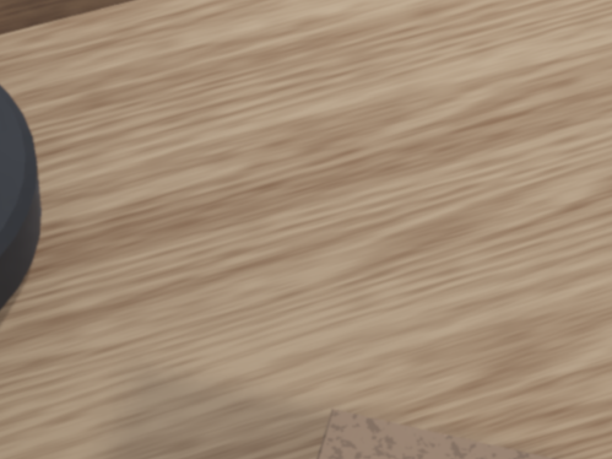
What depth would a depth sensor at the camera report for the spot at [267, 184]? approximately 89.2 cm
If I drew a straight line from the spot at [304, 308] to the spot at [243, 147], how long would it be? approximately 7.9 cm
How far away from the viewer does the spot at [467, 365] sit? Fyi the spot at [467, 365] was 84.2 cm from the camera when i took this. 84.2 cm
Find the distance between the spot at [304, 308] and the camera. approximately 85.6 cm
